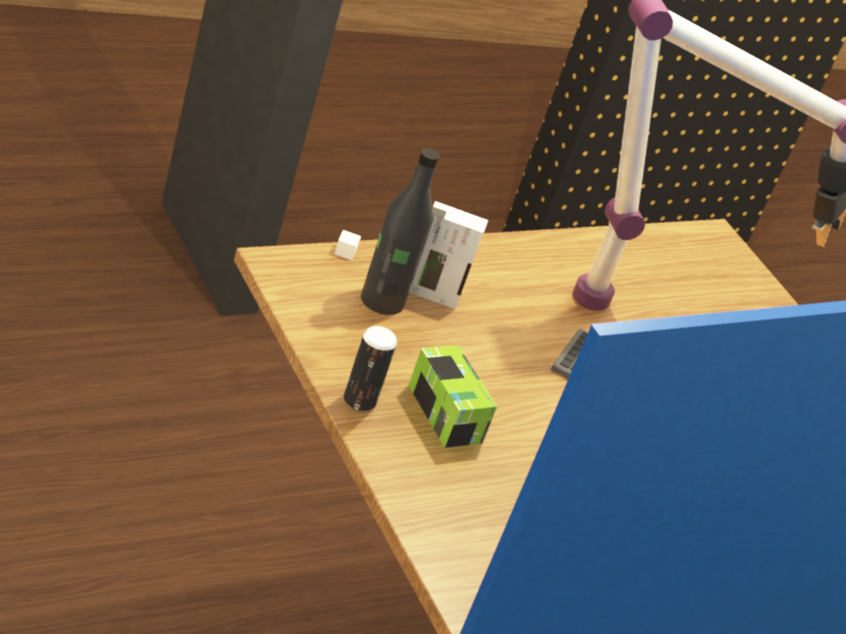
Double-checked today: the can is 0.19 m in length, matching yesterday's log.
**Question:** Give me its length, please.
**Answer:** 0.19 m

